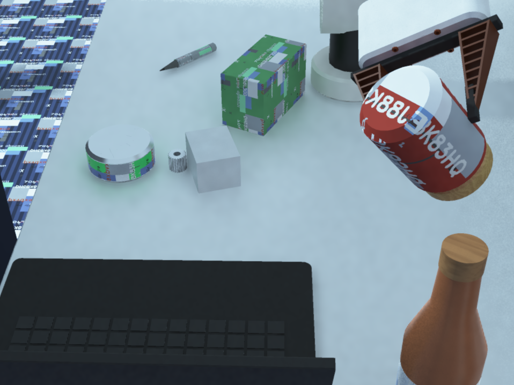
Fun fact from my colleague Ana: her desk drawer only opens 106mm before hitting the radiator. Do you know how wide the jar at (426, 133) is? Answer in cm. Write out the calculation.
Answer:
Depth ≈ 54.3 cm
Edge pixels: (396, 165), (460, 104)
Size in pixels = √((460 − 396)² + (165 − 104)²) = 88 px
Focal length ≈ 800 px
Actual size = depth × size in pixels / focal length = 54.3 × 88 / 800 = 6.0 cm
